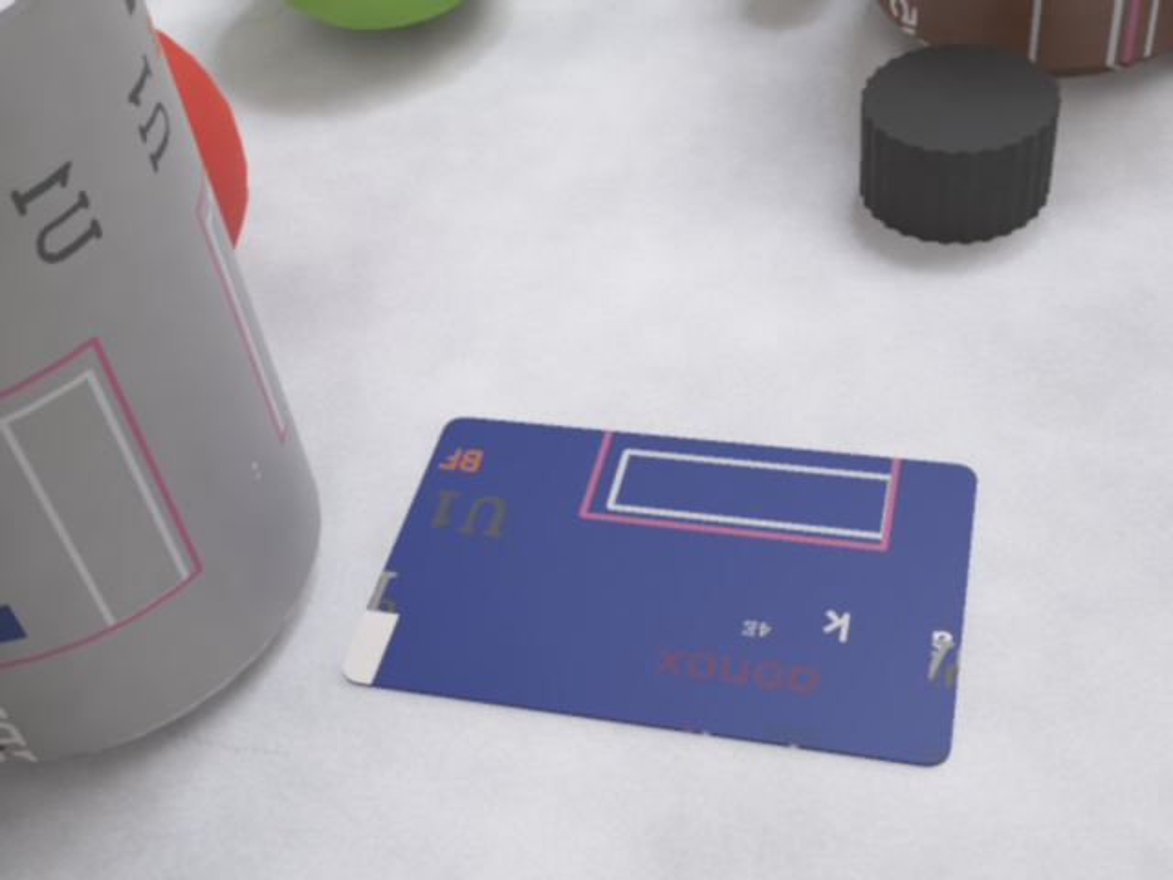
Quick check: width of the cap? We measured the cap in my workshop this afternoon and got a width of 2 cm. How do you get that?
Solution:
Actual size ≈ 2.0 cm (as stated)
Answer: 2.0 cm
